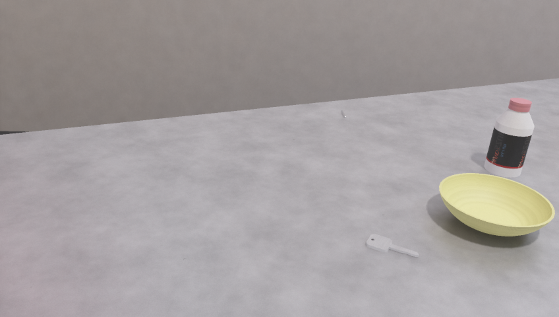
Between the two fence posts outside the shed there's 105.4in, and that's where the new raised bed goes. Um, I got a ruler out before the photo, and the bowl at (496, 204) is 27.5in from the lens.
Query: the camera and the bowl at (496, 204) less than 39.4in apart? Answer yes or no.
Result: Yes
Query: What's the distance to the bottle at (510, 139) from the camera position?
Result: Roughly 30.4in
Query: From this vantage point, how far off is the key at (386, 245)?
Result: Roughly 23.5in
